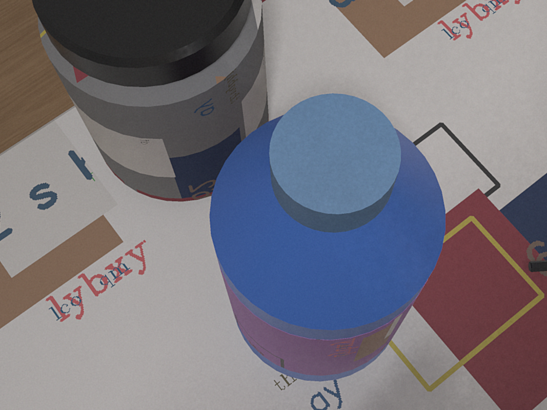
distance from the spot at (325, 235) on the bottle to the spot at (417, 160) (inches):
1.7
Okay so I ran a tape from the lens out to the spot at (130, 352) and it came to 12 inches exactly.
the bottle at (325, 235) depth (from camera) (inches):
7.7
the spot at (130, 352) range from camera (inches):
12
